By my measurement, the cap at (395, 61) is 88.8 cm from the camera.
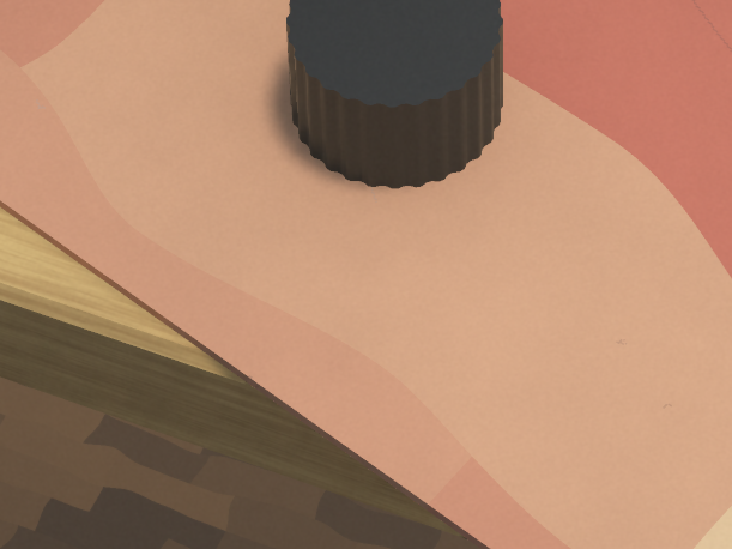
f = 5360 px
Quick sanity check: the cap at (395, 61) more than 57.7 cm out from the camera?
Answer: yes
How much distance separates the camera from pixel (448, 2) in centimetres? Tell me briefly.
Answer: Depth: 89.5 cm.
